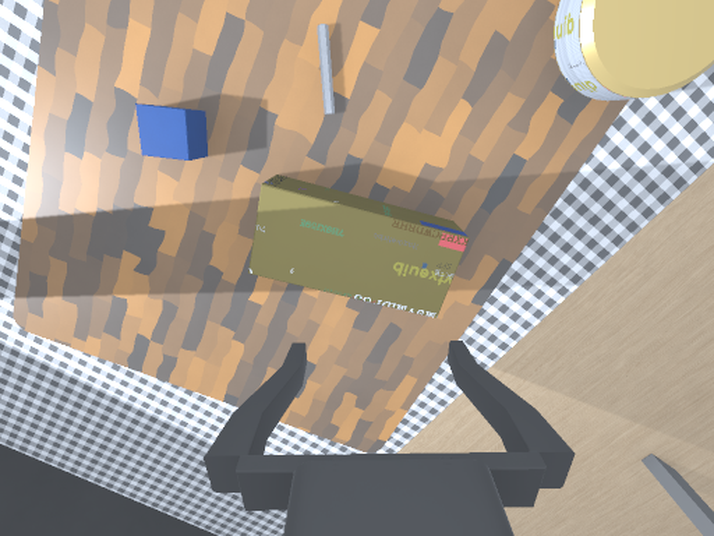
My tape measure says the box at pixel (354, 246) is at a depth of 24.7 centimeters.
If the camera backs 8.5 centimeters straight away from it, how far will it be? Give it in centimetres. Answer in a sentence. Going by the figure you gave, it's 33.2 centimeters.
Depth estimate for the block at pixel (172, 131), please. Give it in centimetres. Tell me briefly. 23.3 centimeters.
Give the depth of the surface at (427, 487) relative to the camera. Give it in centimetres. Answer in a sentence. The camera is 11.1 centimeters from the surface at (427, 487).
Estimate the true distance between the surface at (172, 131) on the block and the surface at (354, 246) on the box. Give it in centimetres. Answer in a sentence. I get 14.5 centimeters.
